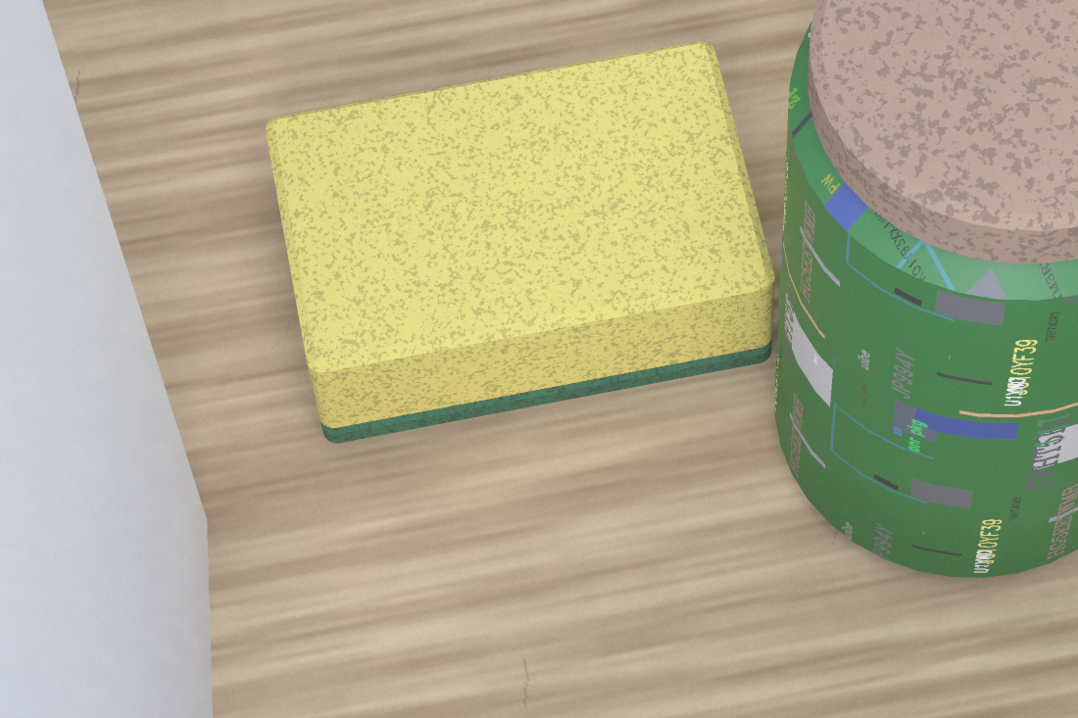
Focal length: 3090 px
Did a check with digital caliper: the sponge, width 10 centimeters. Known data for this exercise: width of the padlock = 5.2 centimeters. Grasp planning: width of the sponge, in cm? 10
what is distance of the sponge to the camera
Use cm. 66
